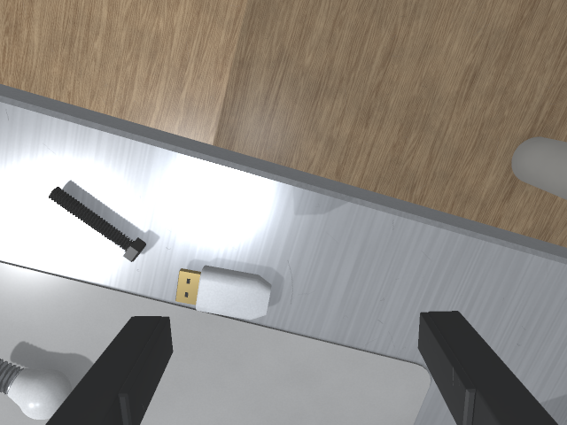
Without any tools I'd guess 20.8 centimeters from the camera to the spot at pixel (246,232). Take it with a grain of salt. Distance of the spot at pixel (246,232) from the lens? About 18.1 centimeters
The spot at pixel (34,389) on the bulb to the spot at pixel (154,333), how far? About 10.8 centimeters
